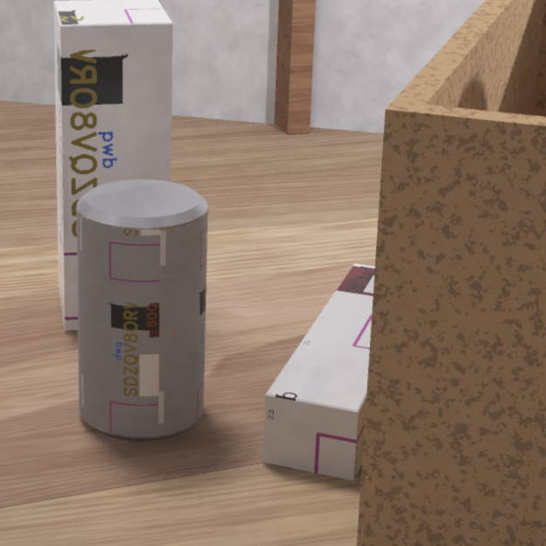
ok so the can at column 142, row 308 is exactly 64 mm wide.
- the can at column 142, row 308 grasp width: 64 mm.
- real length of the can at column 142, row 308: 132 mm.
